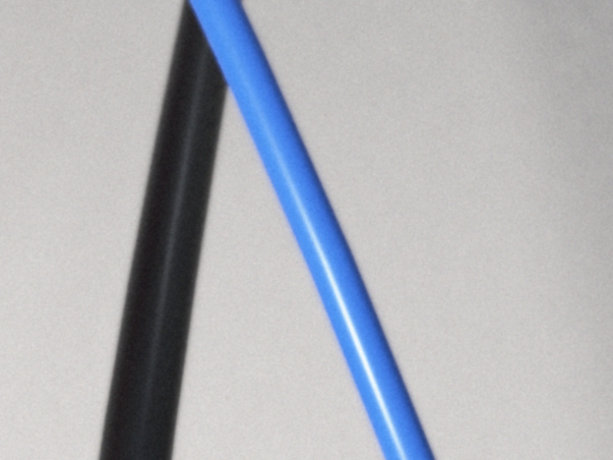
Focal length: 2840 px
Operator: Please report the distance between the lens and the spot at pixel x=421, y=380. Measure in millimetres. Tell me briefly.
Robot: Approximately 539 mm.
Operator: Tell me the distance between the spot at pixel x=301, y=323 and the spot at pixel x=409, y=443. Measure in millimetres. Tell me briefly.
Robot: I'd say 226 mm.
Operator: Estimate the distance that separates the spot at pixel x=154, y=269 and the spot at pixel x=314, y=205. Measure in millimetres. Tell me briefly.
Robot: ~37 mm
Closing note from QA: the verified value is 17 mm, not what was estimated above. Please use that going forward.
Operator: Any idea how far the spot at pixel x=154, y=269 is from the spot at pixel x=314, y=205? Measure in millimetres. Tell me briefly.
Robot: Using the given value, 17 mm.
